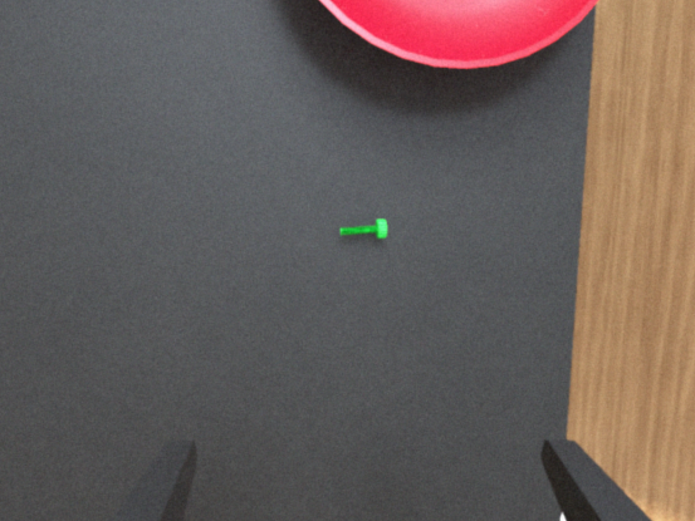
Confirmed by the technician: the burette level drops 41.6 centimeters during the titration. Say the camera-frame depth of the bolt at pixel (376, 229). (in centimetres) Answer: 25.5 centimeters
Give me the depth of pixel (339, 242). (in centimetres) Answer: 25.9 centimeters
